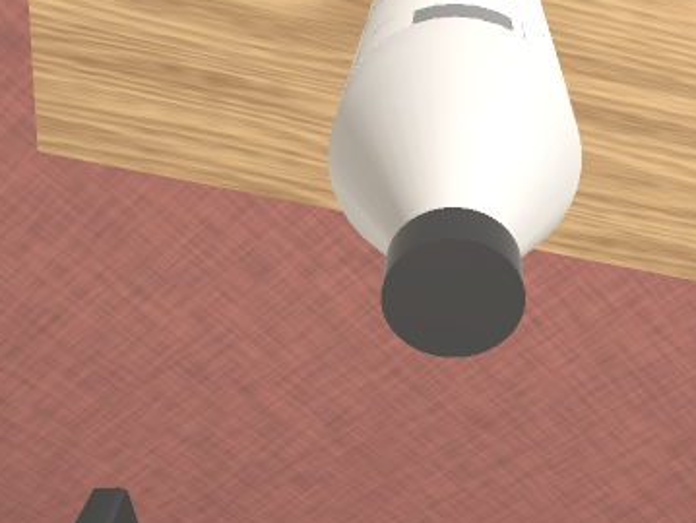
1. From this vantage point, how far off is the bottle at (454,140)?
around 188 mm
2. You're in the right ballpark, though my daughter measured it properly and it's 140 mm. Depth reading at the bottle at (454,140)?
140 mm
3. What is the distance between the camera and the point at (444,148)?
around 140 mm
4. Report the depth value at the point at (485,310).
around 126 mm
